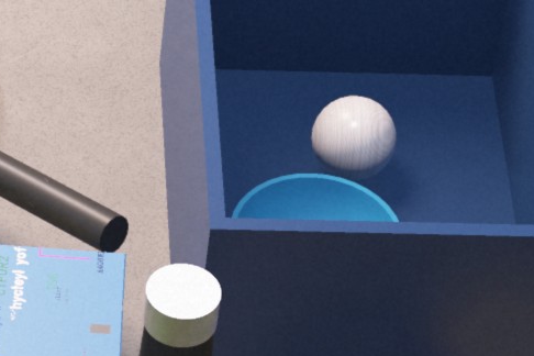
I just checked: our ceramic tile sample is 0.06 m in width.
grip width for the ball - 0.05 m
